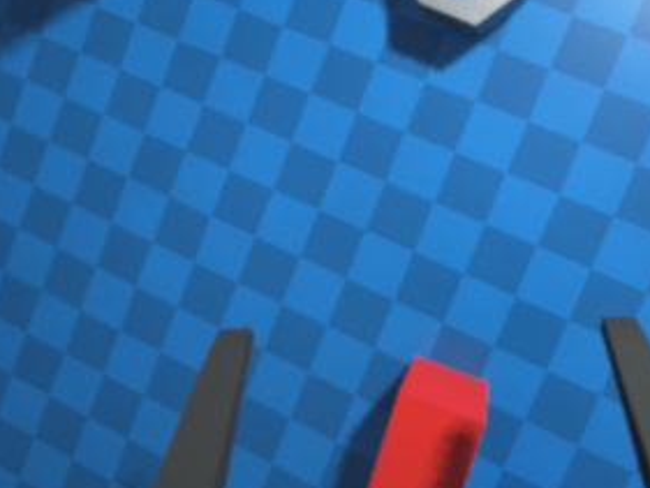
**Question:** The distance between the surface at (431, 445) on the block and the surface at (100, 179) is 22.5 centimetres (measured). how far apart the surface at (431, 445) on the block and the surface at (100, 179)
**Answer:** 22.5 centimetres

